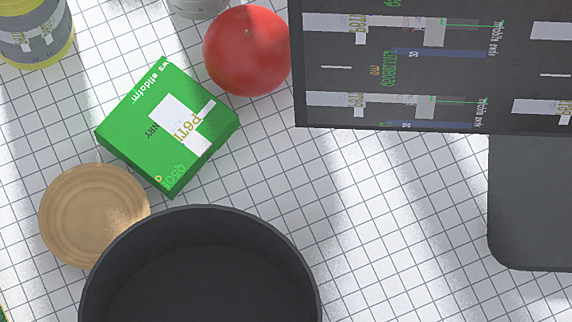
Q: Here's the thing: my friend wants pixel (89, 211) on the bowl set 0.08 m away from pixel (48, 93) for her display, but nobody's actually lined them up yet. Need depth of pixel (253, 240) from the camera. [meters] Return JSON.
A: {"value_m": 1.49}
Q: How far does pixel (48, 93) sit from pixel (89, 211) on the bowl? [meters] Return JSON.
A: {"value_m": 0.1}
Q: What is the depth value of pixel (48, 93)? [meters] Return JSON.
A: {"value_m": 1.57}
